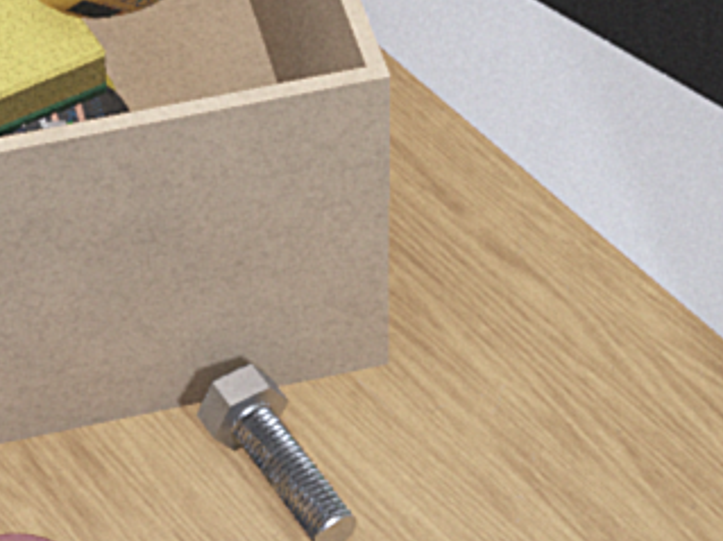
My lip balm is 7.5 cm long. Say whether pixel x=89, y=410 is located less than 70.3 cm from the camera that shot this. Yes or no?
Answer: no
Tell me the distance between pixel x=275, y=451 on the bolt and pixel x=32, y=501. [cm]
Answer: 10.3 cm
